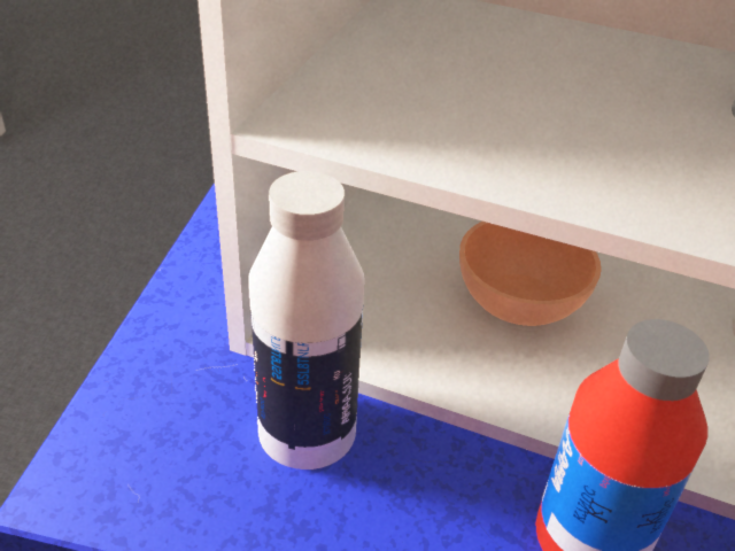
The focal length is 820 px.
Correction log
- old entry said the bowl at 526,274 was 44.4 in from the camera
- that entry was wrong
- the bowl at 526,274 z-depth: 20 in
